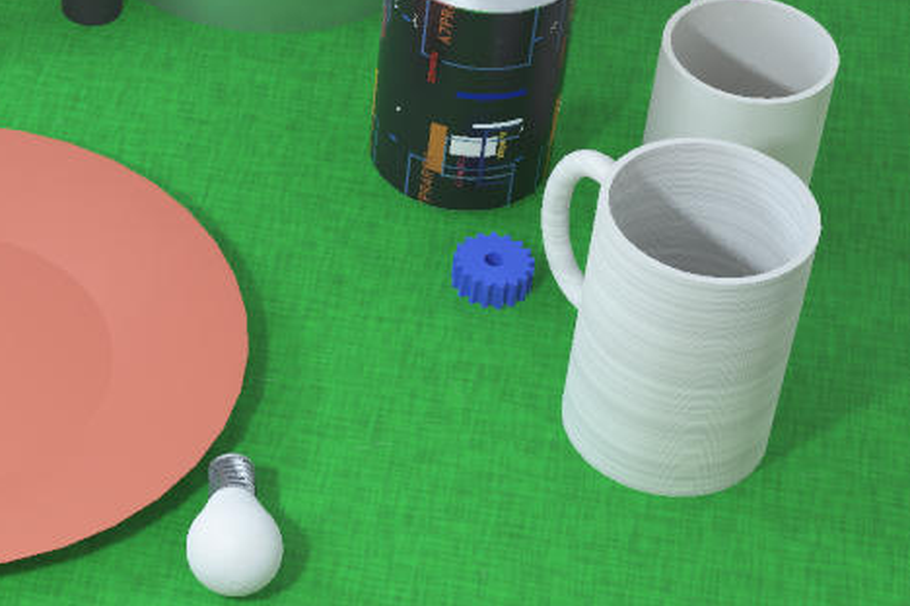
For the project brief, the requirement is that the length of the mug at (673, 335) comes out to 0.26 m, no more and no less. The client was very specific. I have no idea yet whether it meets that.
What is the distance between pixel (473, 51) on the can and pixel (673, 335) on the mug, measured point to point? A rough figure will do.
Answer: 0.15 m
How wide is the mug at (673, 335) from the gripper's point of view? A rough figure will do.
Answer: 0.08 m
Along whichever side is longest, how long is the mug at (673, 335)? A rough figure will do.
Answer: 0.13 m
